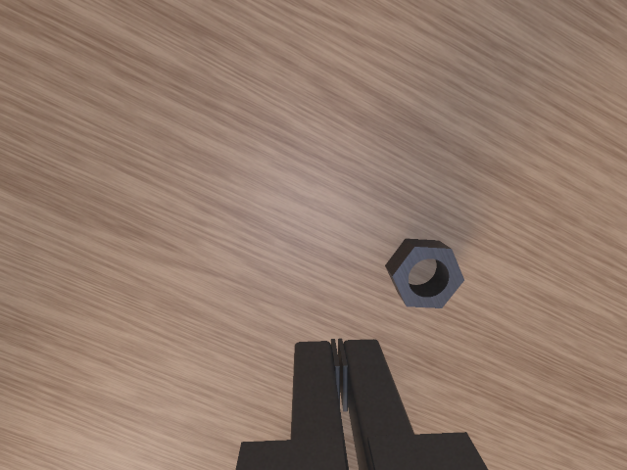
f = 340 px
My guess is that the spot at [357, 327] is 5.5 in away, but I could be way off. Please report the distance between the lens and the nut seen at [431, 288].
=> 5.7 in.
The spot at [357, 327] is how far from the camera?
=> 6.2 in.
